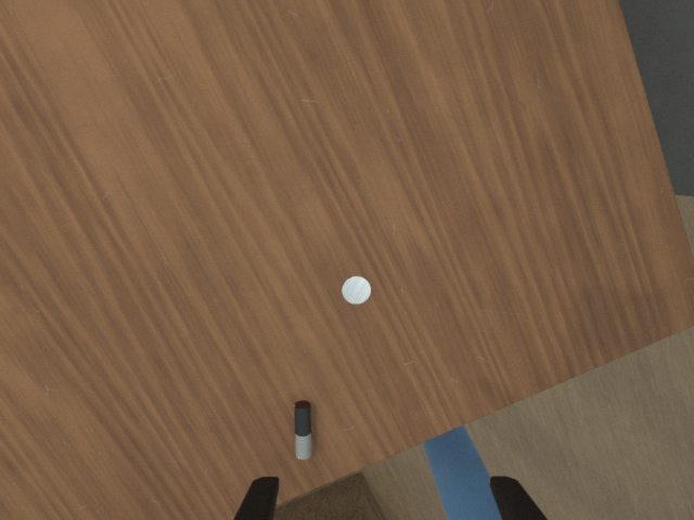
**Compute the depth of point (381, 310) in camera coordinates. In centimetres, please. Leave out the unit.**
36.8

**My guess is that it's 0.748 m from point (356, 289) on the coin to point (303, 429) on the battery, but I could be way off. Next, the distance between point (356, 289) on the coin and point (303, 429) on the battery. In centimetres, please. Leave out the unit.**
13.2

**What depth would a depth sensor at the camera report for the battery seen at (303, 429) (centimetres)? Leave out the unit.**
37.3

